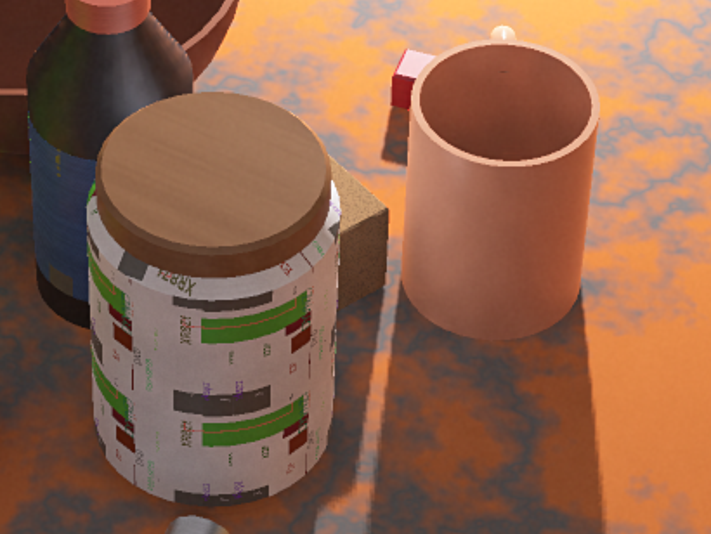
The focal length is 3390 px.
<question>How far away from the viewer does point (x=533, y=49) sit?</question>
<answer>127.2cm.</answer>
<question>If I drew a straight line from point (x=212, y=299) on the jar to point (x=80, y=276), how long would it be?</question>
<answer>13.6cm.</answer>
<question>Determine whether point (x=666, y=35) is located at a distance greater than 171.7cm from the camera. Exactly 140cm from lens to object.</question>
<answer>No.</answer>
